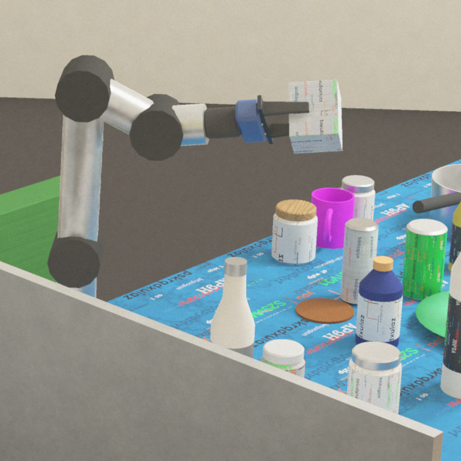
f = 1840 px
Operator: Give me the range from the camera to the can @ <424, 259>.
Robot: The can @ <424, 259> is at a depth of 2.96 meters.
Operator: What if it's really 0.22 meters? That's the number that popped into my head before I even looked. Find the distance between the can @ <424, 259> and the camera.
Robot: The range from the camera to the can @ <424, 259> is 2.96 meters.
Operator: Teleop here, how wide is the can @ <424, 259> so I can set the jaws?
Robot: The can @ <424, 259> has a width of 0.07 meters.
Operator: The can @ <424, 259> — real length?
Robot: The true length of the can @ <424, 259>, not its pixel size, is 0.13 meters.
